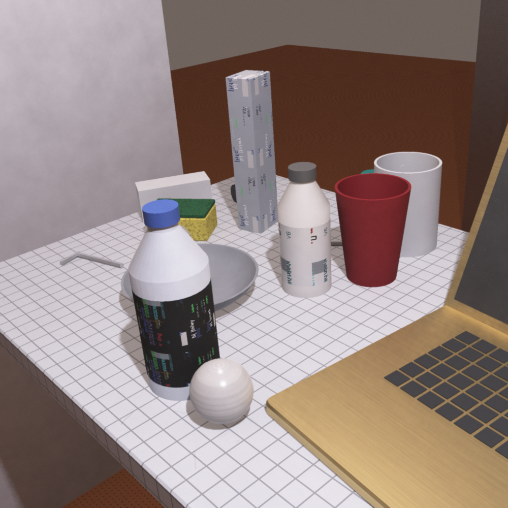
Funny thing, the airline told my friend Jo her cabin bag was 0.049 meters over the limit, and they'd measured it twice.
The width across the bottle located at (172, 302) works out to 0.067 meters.
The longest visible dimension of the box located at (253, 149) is 0.216 meters.
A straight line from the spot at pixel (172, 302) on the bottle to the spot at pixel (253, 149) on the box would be 0.354 meters long.
